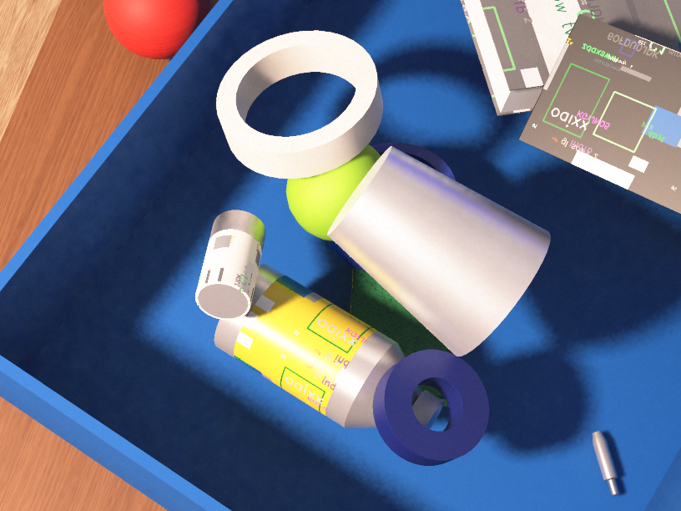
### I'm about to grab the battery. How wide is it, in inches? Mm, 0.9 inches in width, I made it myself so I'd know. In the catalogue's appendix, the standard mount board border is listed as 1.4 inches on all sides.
0.9

